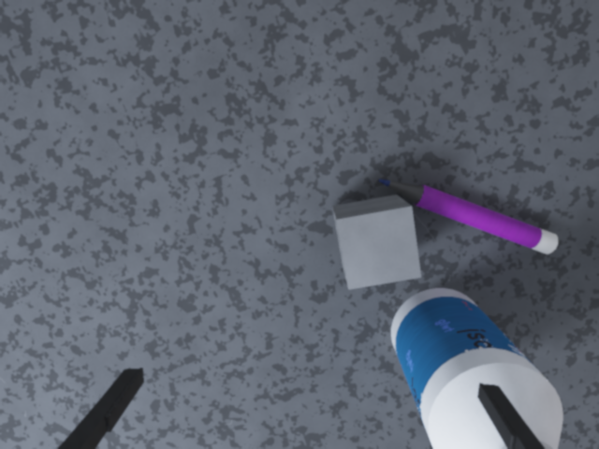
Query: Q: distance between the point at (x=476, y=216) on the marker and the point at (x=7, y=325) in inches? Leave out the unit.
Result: 13.1
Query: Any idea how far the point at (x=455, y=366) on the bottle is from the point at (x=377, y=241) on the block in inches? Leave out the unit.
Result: 3
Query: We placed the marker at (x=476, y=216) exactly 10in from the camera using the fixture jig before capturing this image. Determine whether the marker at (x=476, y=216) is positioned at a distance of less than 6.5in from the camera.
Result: nope
